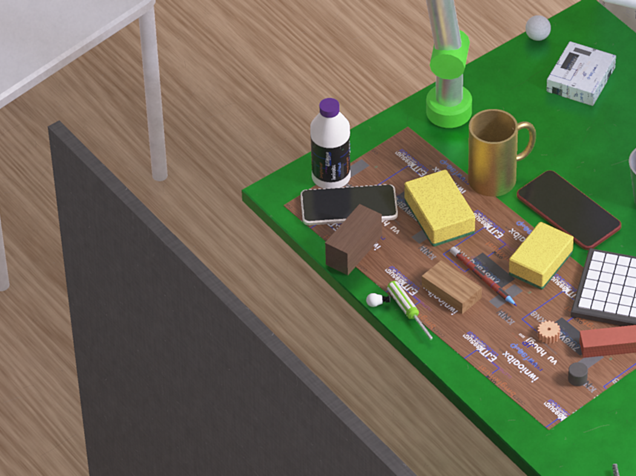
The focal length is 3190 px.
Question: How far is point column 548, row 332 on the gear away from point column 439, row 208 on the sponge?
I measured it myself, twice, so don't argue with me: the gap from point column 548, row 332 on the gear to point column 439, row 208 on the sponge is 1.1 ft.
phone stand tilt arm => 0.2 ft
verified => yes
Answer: 1.1 ft.

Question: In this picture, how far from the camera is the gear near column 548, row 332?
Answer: 18.5 ft.

